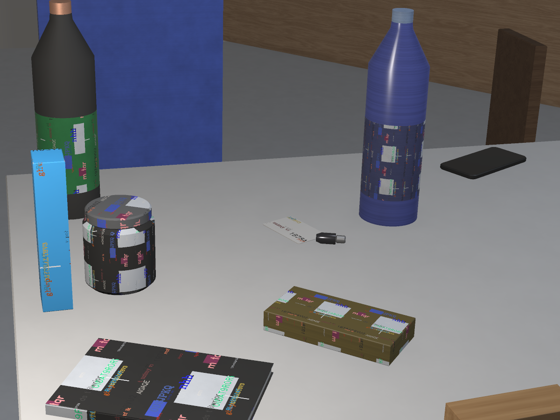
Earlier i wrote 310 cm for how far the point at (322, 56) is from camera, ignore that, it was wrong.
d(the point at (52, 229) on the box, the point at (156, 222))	31 cm
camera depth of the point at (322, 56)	555 cm
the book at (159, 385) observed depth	106 cm
